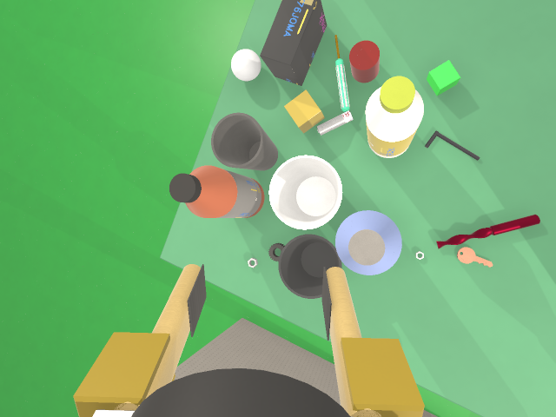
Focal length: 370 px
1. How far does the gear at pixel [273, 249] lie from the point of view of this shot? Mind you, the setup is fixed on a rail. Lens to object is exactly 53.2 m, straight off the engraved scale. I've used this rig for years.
53.2 m can't be right. It looks like about 53.2 cm.
